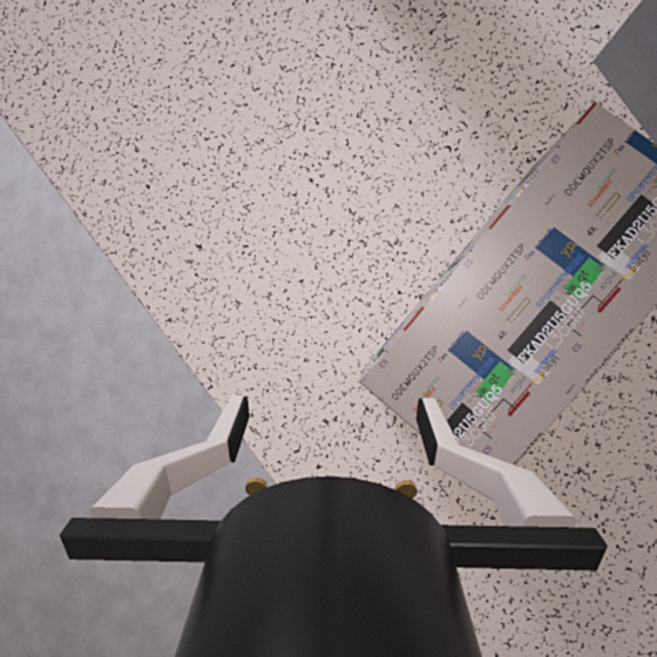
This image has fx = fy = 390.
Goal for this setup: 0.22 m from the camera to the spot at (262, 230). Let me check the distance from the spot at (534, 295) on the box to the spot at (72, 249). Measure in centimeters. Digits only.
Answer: 116.8
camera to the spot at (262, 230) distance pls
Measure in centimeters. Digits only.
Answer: 28
